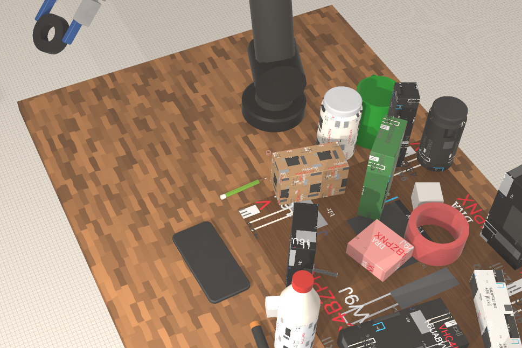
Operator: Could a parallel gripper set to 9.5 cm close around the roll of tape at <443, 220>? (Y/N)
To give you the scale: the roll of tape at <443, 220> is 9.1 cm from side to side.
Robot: Y
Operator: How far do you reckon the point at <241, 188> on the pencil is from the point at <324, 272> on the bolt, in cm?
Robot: approximately 21.2 cm
